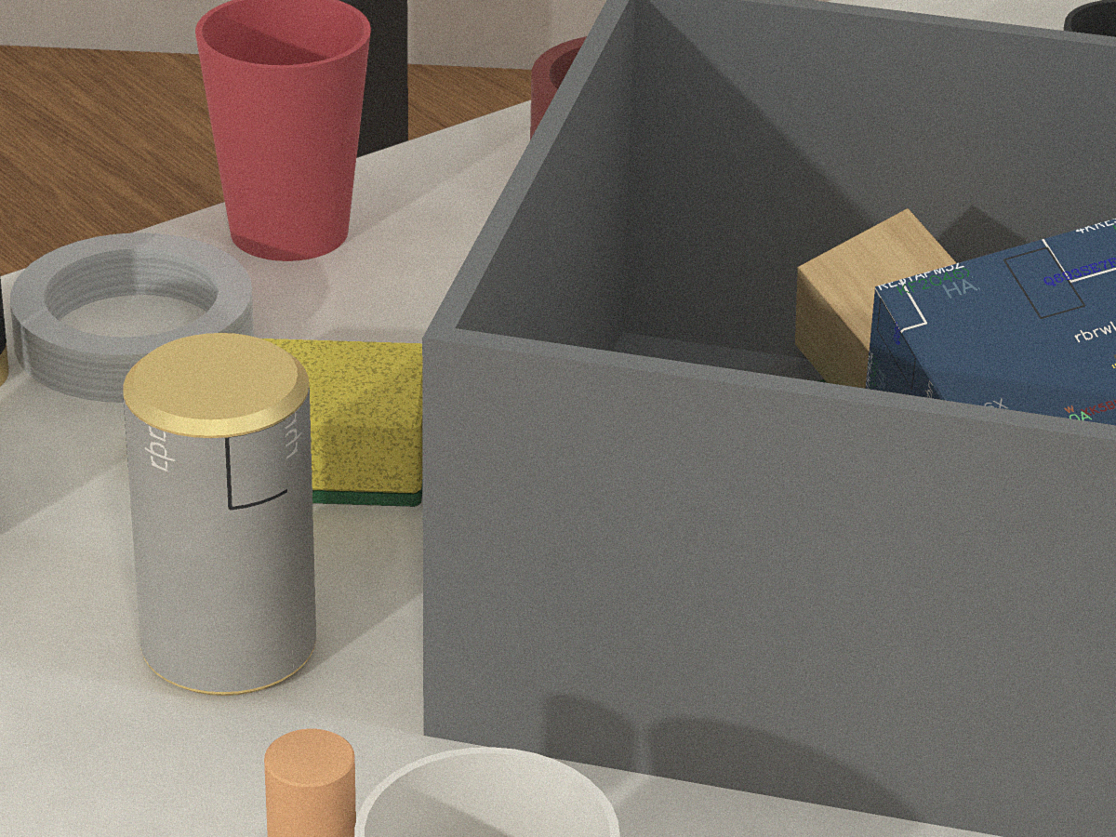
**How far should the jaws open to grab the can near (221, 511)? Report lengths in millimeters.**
65 millimeters

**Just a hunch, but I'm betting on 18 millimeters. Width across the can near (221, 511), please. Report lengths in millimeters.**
65 millimeters

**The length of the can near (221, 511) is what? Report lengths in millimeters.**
133 millimeters

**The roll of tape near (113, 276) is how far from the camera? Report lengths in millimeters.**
1308 millimeters

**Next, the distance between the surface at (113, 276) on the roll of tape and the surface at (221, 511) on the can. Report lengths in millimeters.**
310 millimeters

